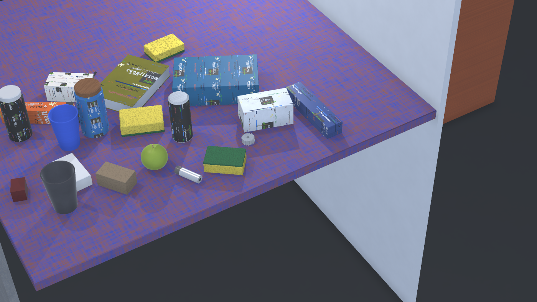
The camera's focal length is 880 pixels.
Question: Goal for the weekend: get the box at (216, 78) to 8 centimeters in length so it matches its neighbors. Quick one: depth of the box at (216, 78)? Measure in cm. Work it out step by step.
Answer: Real span ~ 22.9 cm
Opposite edges: (172, 82), (258, 78)
Apparent span = sqrt((258 - 172)**2 + (82 - 78)**2) = 86 px
Depth = focal length * real span / apparent span = 880 * 22.9 / 86 = 234.3 cm
